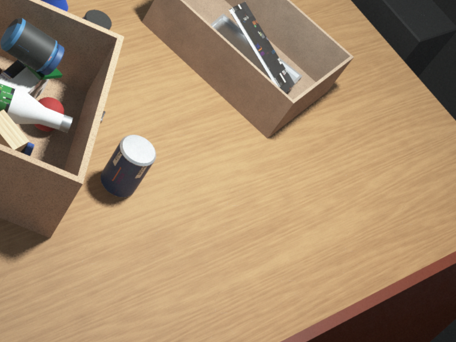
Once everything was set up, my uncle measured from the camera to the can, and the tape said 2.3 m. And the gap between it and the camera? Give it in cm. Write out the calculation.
Distance ≈ 230.0 cm (given)
There's nothing to calculate: the depth is 230.0 cm.
